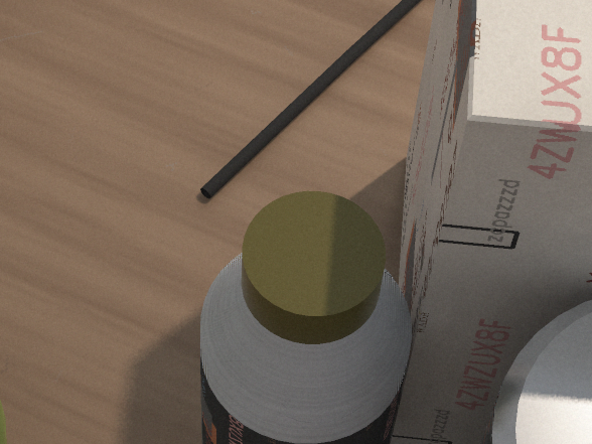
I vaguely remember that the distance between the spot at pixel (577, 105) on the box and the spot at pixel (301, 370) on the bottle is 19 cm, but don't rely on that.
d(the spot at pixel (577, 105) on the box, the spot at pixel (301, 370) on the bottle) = 8.7 cm
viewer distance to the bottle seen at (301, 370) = 34.9 cm
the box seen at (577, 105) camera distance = 30.1 cm
